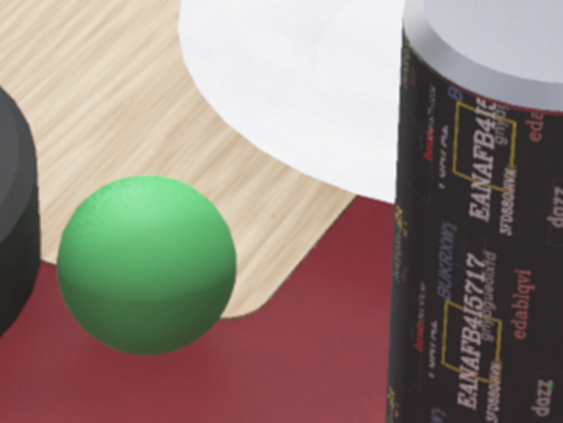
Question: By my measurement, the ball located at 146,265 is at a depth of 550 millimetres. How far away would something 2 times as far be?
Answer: 1100 millimetres

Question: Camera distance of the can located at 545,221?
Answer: 489 millimetres

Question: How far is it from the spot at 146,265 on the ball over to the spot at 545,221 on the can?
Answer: 94 millimetres

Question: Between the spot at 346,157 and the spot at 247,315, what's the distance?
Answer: 46 millimetres

